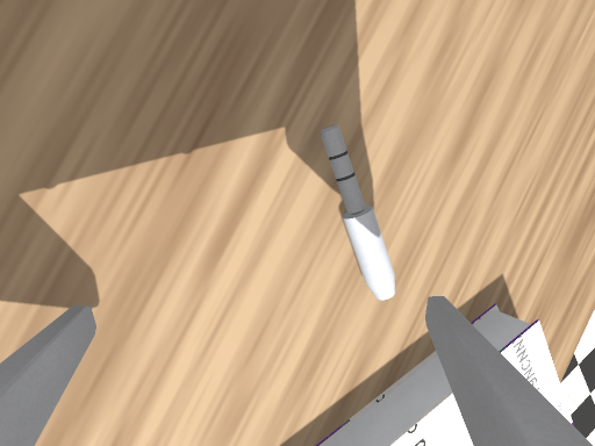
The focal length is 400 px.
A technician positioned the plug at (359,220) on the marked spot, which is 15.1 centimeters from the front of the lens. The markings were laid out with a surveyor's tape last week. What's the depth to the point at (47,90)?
12 centimeters.
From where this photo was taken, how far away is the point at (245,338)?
15.3 centimeters.
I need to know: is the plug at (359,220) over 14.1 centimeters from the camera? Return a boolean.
True
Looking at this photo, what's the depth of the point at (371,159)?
16.3 centimeters.
